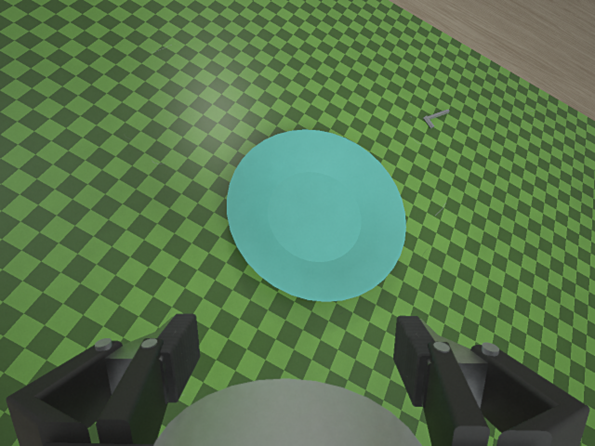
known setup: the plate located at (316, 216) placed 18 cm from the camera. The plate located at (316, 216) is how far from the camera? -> 18 cm
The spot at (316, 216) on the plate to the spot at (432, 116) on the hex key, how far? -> 13.6 cm
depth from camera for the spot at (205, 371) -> 14.1 cm
